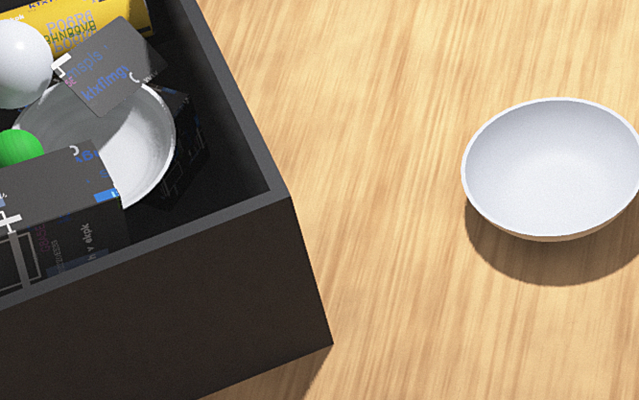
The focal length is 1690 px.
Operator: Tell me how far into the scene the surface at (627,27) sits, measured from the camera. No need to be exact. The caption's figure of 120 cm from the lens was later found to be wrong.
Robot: about 139 cm
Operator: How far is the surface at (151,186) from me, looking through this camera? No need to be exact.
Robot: about 124 cm
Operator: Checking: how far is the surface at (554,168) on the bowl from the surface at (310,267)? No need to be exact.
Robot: about 24 cm
